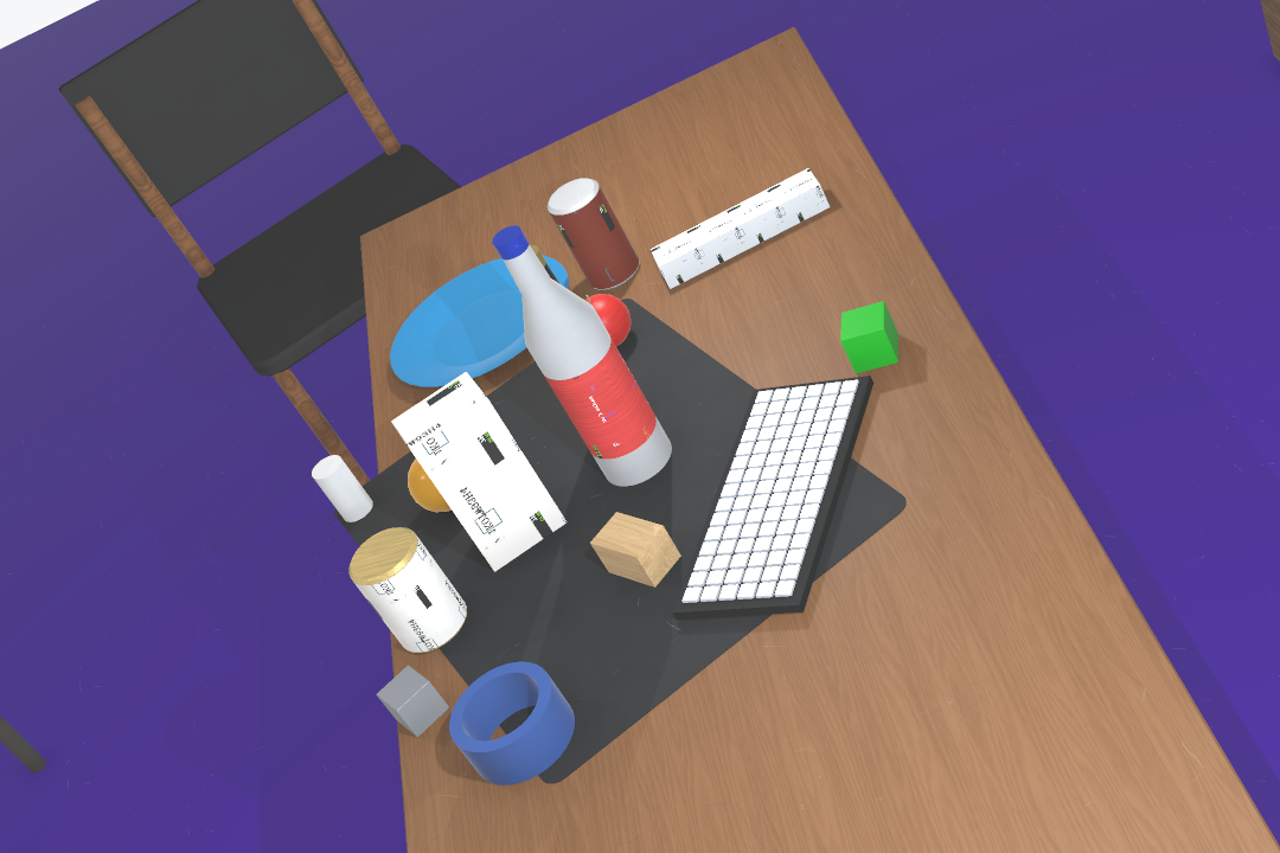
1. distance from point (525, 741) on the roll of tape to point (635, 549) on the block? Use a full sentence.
The direct distance between point (525, 741) on the roll of tape and point (635, 549) on the block works out to 22 cm.
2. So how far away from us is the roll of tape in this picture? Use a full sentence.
The distance from the camera to the roll of tape is 158 cm.
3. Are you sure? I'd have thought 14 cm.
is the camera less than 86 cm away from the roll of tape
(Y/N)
N
